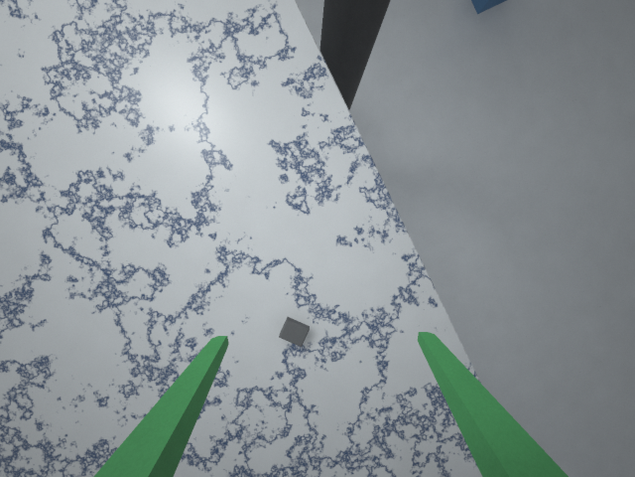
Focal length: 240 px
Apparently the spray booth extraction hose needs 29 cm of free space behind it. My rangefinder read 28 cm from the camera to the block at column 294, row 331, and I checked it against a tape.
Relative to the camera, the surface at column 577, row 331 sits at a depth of 116.1 cm.
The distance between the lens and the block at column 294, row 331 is 28 cm.
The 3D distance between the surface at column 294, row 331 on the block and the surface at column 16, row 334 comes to 31.2 cm.
